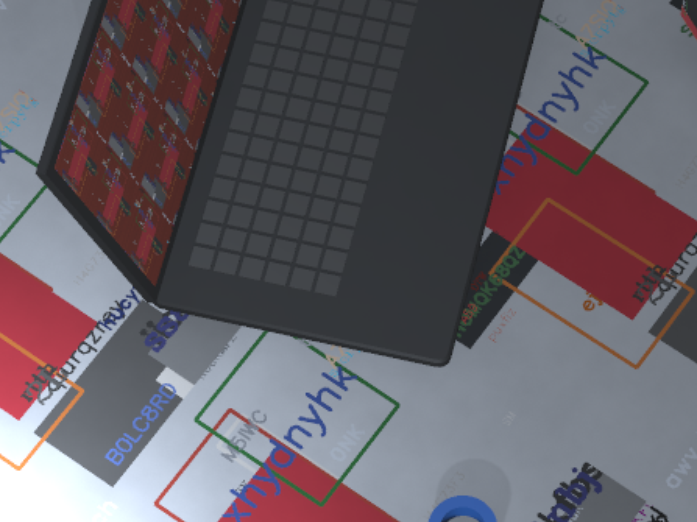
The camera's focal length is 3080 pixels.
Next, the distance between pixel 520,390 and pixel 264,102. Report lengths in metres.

0.3

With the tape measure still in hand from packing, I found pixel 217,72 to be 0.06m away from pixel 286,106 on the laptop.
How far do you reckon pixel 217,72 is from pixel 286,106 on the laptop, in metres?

0.06

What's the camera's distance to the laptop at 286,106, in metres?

2.43

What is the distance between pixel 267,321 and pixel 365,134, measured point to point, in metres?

0.17

